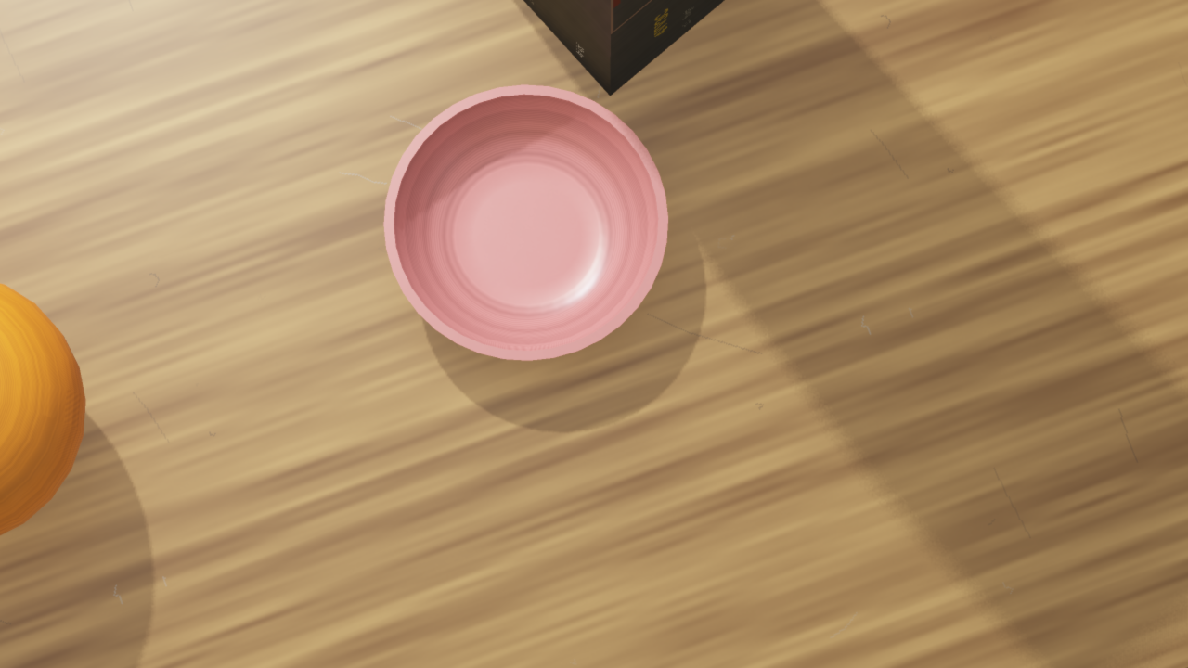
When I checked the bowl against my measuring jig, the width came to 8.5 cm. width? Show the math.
Real span = 8.5 cm, as given
No estimate is needed, so the answer is 8.5 cm.
